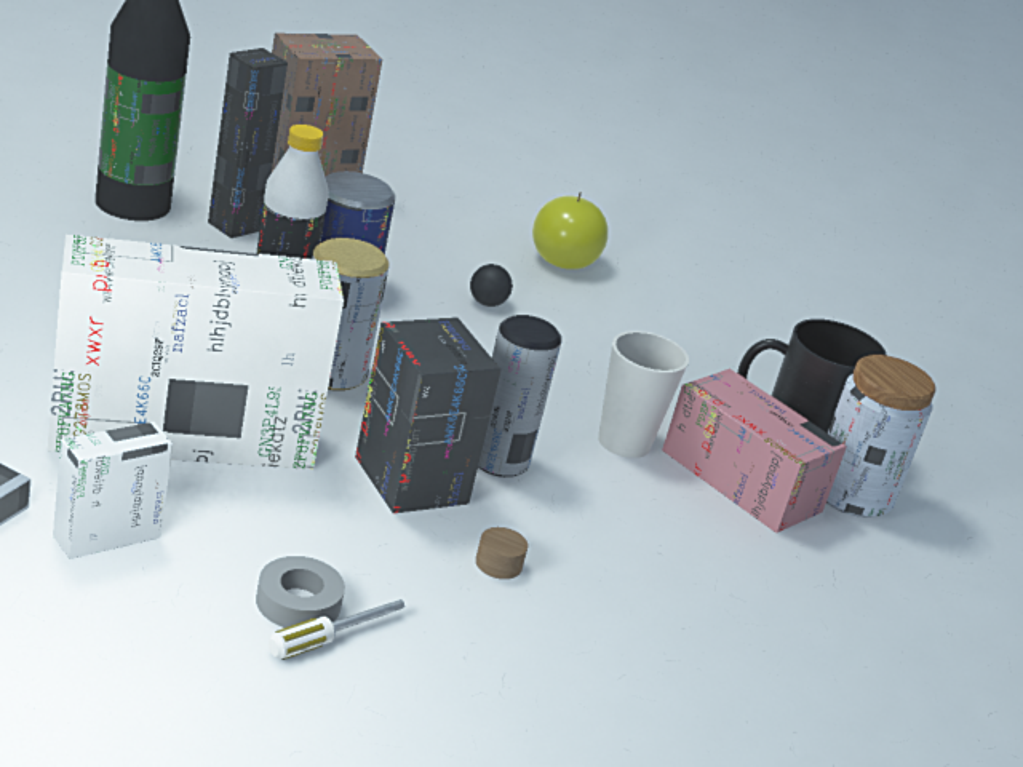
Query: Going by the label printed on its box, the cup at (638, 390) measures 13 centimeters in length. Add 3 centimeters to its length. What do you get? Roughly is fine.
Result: 16 centimeters.
